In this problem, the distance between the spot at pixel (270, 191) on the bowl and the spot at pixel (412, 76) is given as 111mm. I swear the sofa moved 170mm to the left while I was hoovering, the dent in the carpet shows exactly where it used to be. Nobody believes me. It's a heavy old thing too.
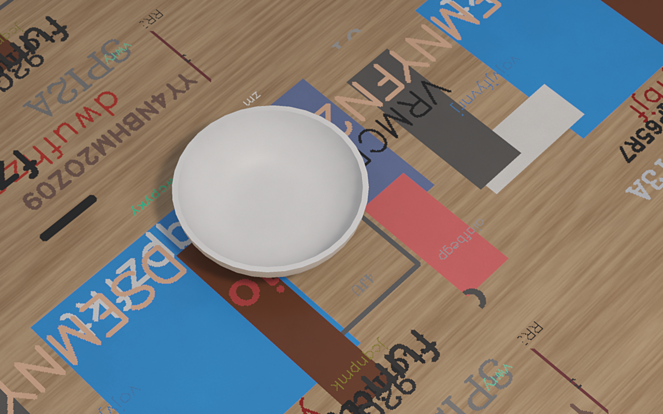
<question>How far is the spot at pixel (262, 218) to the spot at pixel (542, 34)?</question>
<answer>approximately 202mm</answer>
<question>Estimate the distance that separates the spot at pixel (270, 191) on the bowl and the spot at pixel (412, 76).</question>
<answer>111mm</answer>
